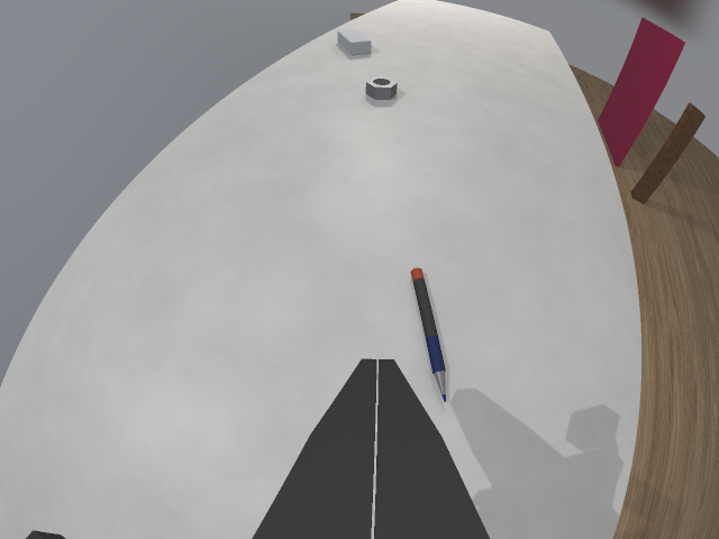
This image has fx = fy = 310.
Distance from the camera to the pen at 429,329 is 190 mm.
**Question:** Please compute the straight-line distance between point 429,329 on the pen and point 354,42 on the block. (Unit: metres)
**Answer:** 0.478 m.

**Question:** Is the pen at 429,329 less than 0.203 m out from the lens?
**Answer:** Yes.

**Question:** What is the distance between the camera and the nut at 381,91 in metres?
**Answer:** 0.342 m.

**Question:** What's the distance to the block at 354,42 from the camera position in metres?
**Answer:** 0.423 m.

